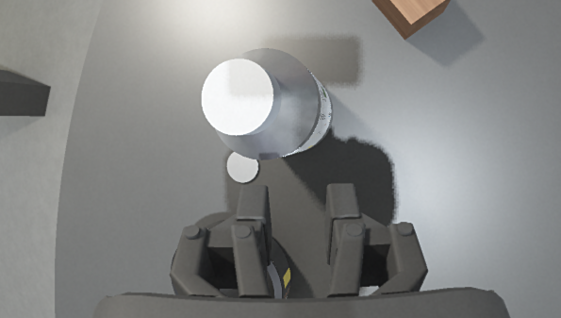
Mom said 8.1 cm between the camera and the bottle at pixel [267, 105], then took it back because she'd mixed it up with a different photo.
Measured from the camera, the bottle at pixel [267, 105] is 13 cm away.
